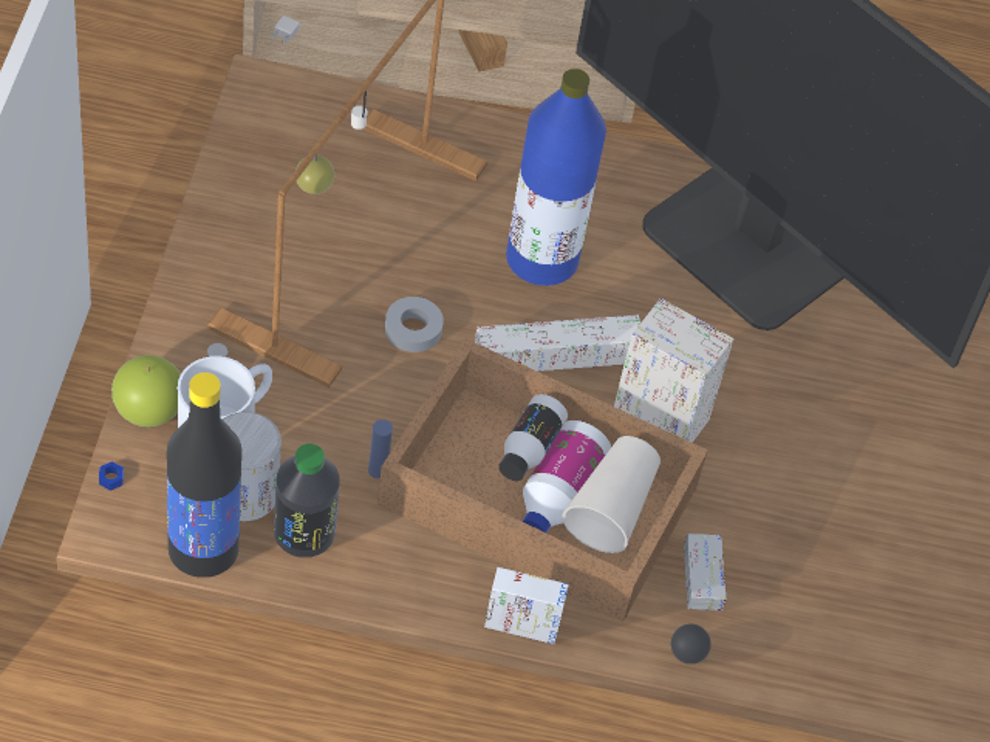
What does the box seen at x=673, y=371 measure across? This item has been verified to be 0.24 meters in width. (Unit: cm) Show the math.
True span ≈ 24.0 cm (given)
There's nothing to calculate: the width is 24.0 cm.
